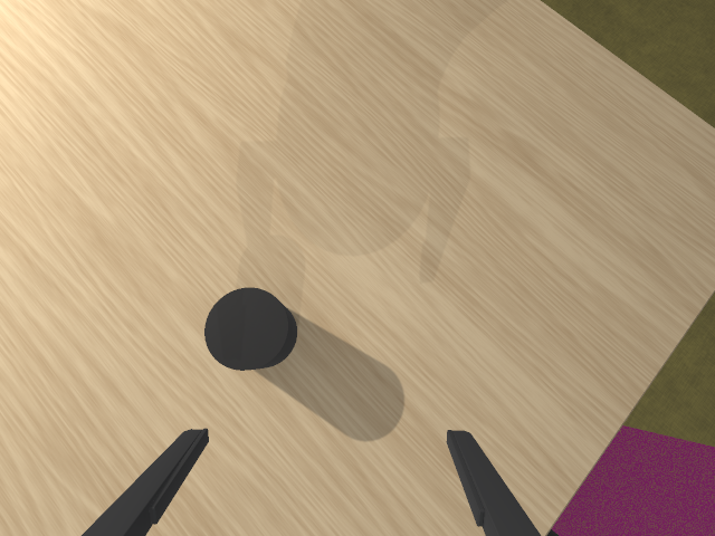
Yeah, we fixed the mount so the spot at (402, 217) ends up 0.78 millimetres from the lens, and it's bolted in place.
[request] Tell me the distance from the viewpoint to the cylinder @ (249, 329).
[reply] 145 millimetres
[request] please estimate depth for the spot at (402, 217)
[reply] I think there's been a mix-up: it looks like 200 millimetres, not 0.78 millimetres.
